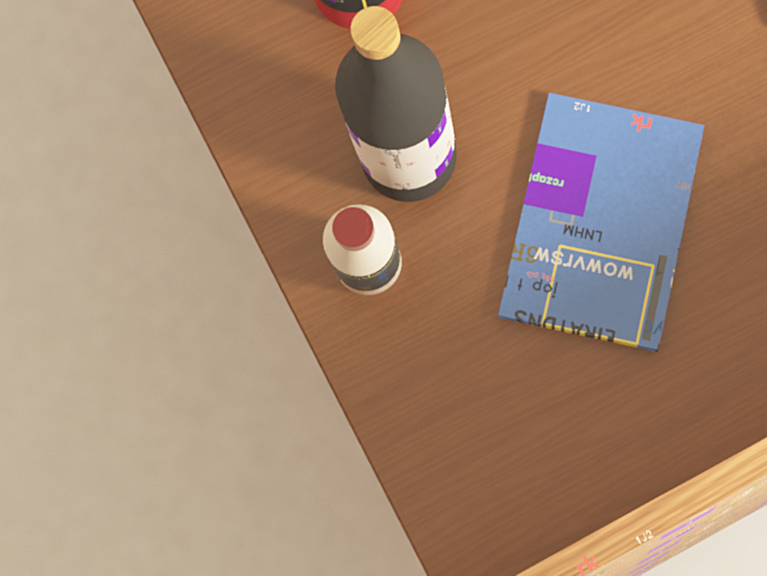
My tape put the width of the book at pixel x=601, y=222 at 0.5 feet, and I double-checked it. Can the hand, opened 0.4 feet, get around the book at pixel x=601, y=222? No
